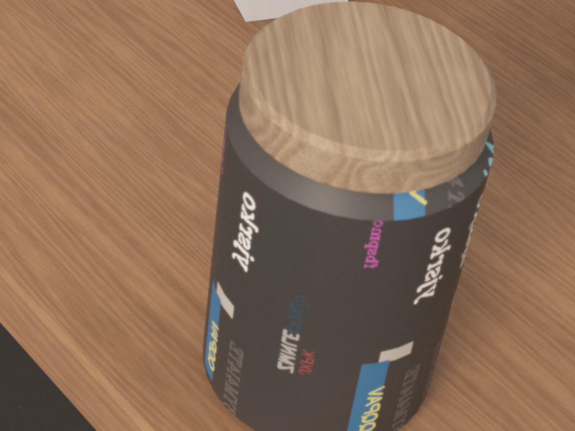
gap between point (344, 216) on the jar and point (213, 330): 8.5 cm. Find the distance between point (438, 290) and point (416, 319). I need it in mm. 11 mm
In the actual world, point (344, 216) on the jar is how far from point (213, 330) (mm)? 85 mm
